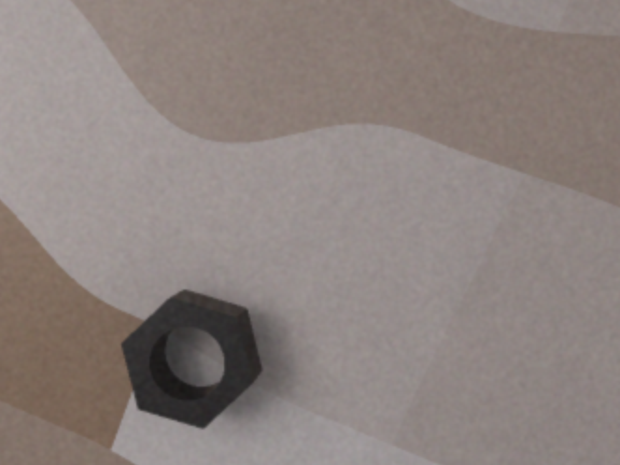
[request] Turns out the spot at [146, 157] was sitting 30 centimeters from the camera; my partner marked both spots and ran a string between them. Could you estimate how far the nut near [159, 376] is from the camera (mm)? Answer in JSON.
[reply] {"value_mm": 293}
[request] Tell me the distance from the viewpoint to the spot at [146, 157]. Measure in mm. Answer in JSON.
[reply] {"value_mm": 300}
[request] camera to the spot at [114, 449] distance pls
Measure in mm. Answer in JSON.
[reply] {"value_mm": 308}
